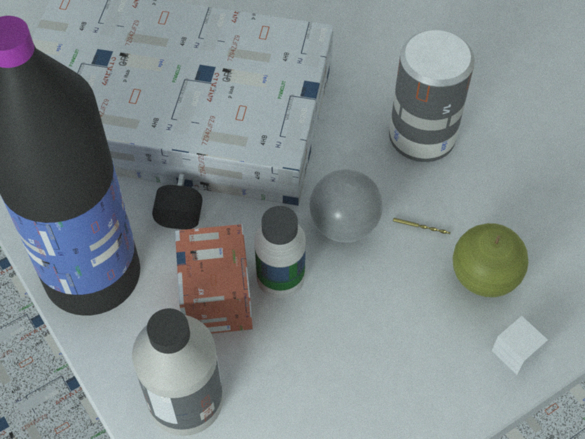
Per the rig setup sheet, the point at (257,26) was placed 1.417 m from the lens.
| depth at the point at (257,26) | 1.417 m |
